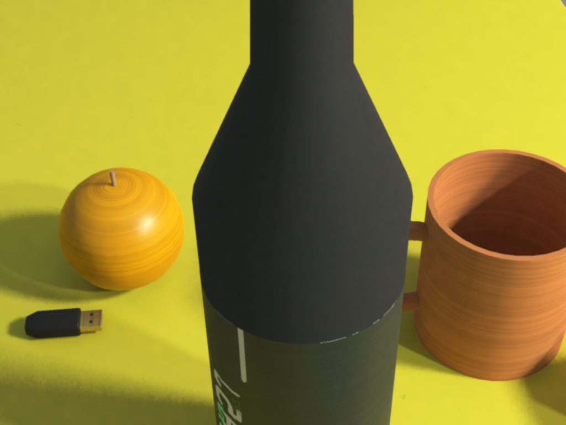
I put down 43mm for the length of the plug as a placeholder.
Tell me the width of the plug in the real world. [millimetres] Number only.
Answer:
16
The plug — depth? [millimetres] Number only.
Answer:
511
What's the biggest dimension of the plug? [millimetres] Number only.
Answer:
42
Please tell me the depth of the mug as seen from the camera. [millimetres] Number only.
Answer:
447
